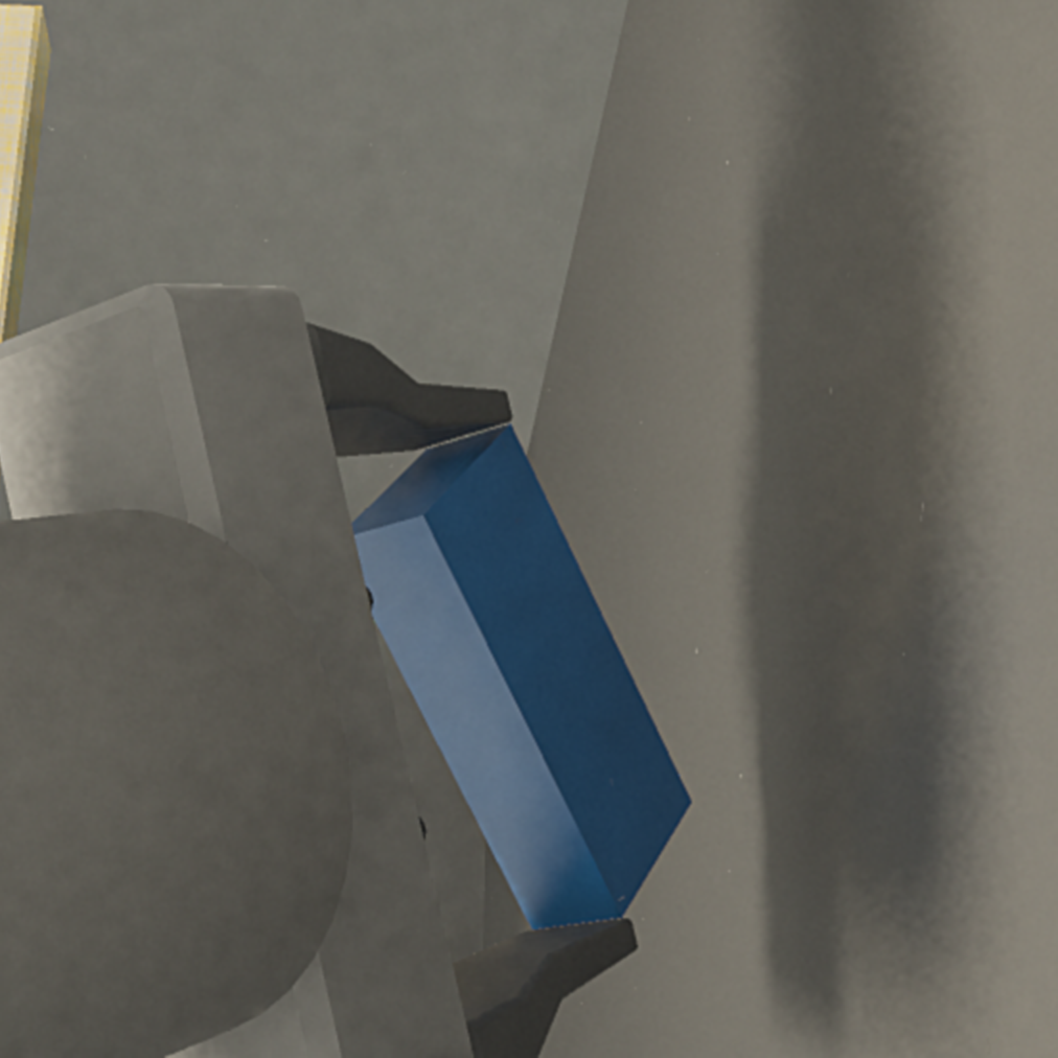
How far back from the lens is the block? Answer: 14 inches
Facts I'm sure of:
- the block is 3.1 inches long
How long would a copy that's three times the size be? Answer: 9.3 inches
